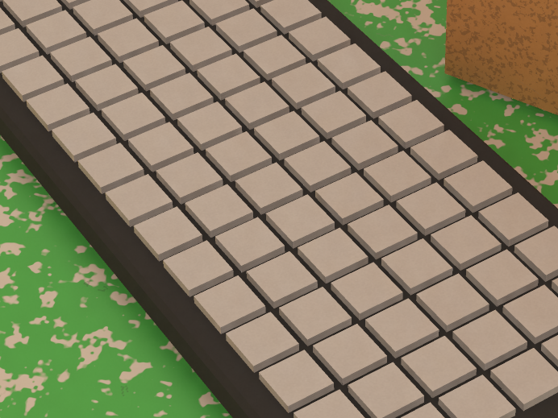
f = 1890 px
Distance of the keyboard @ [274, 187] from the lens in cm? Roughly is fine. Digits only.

62

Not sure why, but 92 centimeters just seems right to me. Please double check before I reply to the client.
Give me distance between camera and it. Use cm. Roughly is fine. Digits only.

62

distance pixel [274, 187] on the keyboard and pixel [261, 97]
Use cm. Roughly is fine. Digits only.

5

